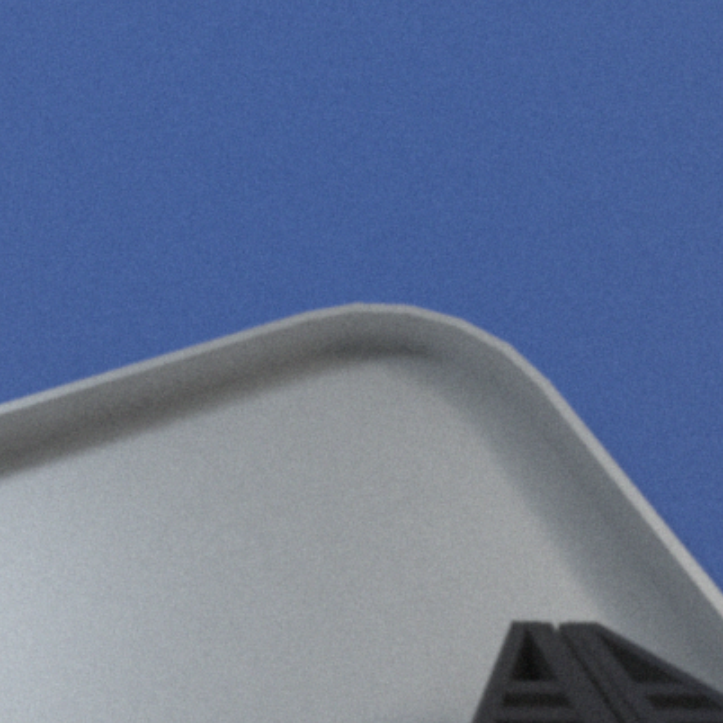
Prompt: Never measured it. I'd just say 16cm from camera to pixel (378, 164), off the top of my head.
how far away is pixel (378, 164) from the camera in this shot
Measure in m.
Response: 0.202

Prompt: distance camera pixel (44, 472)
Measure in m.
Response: 0.134

